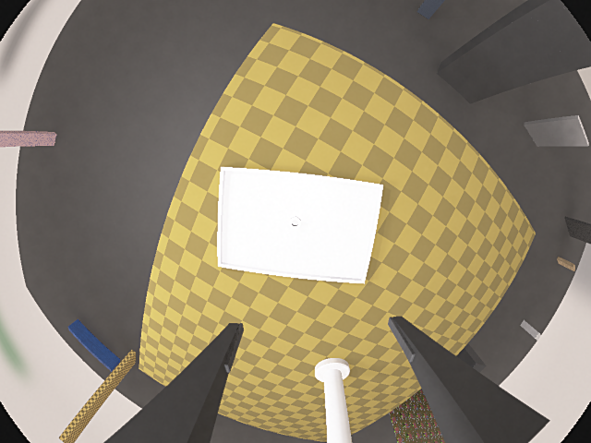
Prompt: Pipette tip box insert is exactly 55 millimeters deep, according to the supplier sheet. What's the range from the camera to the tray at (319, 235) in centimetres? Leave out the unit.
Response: 38.7

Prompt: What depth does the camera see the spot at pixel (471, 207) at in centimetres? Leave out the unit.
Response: 36.2

